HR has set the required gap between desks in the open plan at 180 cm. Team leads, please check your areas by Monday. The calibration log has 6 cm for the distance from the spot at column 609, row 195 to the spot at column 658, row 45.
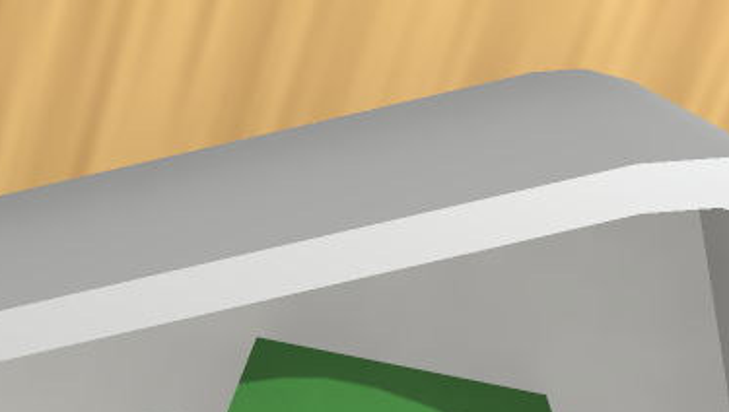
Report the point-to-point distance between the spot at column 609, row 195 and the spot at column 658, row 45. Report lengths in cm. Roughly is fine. 6 cm
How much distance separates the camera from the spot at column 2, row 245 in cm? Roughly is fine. 9 cm
